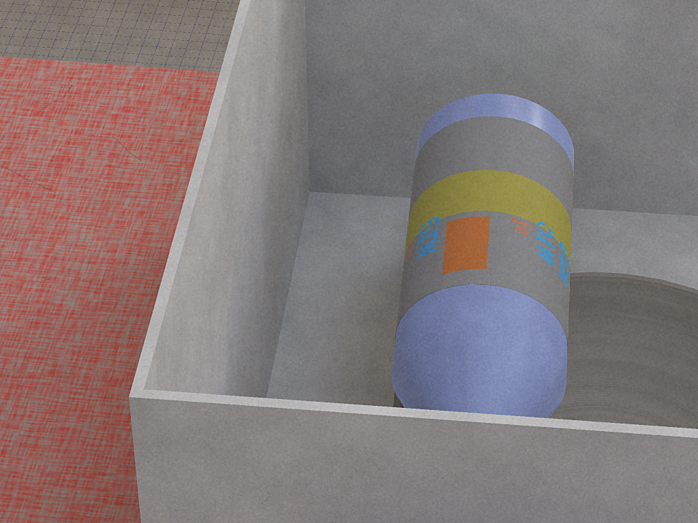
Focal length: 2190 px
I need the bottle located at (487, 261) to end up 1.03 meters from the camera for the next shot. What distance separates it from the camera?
~0.87 meters
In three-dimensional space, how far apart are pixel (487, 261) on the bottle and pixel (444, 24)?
~0.24 meters
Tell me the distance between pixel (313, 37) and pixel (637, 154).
~0.17 meters
